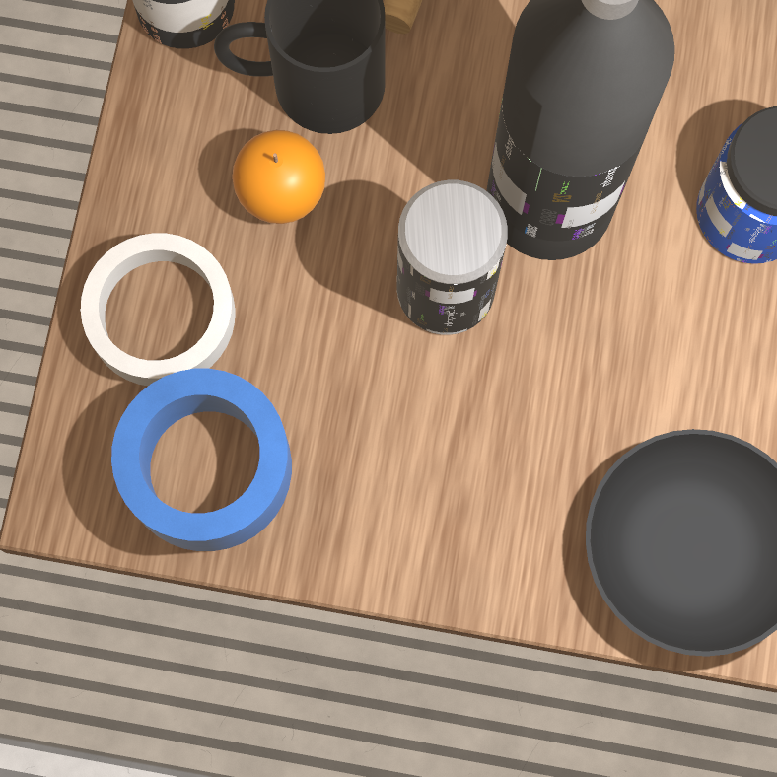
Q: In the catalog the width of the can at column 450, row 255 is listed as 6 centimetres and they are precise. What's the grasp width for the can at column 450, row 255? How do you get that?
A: True size ≈ 6.0 cm (given)
No estimate is needed, so the answer is 6.0 cm.
